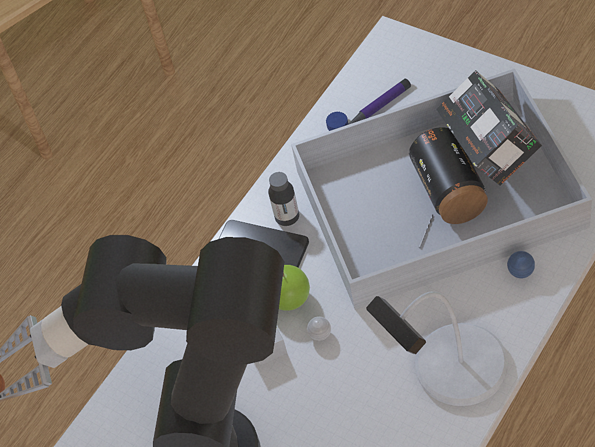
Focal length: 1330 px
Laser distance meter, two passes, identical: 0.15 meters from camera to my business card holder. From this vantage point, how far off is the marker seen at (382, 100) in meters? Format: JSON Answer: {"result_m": 2.31}
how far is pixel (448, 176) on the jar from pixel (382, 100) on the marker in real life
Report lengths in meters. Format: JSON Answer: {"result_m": 0.26}
